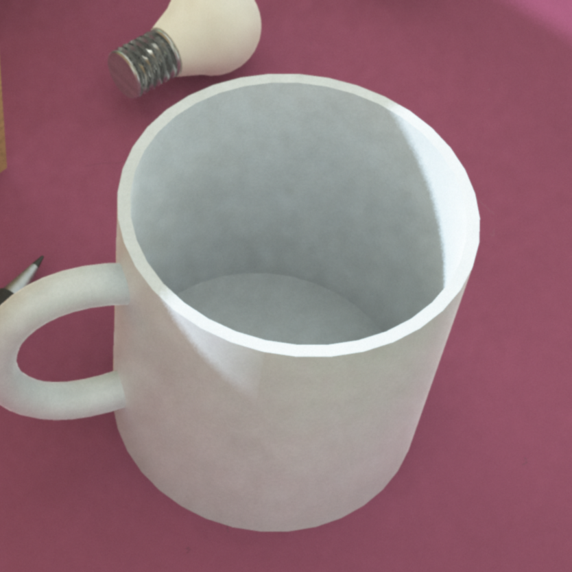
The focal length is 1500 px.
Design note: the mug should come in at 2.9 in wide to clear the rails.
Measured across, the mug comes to 3.5 in.
